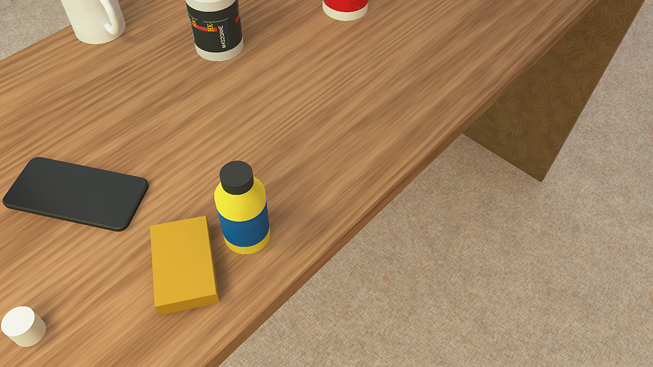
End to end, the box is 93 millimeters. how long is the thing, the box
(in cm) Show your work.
Real span: about 9.3 cm (as stated)
Answer: 9.3 cm
